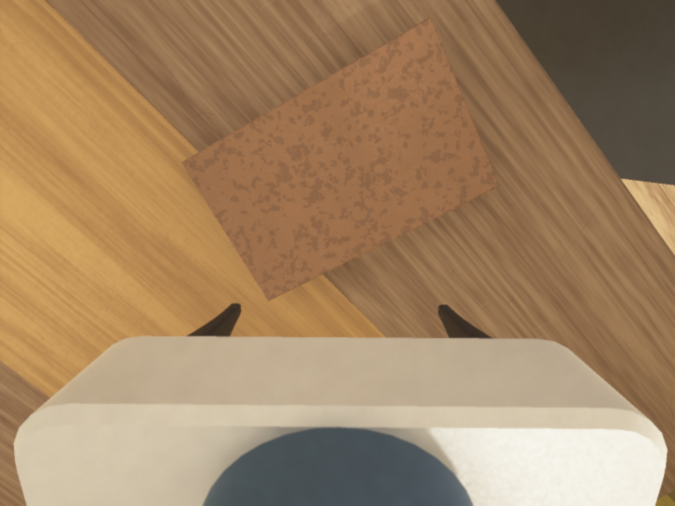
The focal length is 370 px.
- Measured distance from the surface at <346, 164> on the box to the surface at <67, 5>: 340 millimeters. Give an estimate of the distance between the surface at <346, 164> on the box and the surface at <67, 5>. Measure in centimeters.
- 34 cm
